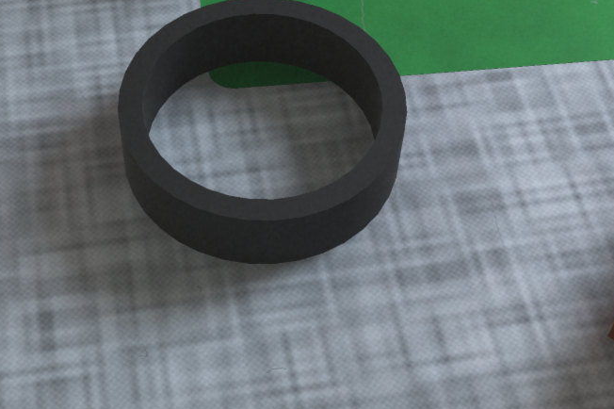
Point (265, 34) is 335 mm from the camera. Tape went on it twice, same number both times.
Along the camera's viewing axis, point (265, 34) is 335 mm out.
